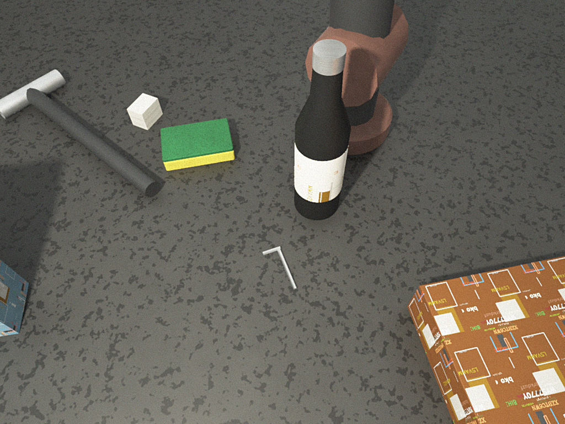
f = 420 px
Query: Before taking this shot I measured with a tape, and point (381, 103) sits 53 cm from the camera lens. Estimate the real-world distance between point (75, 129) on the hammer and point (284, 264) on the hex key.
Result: 32 cm
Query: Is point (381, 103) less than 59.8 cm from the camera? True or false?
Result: true
